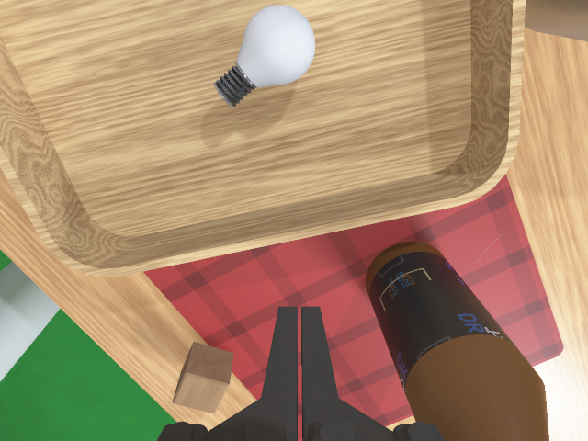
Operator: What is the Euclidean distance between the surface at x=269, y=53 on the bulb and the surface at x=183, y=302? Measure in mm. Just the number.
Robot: 189
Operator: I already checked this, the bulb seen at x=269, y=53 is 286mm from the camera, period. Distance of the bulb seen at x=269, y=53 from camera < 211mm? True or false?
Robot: False.
